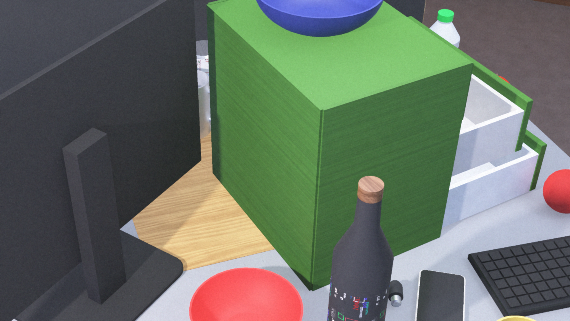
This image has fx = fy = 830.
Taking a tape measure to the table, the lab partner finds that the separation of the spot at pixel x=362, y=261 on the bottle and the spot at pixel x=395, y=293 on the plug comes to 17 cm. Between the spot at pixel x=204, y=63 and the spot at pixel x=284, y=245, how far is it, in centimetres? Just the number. 31.7
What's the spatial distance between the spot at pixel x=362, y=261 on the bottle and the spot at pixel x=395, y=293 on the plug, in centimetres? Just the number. 17
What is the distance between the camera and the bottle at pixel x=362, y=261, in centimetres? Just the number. 73
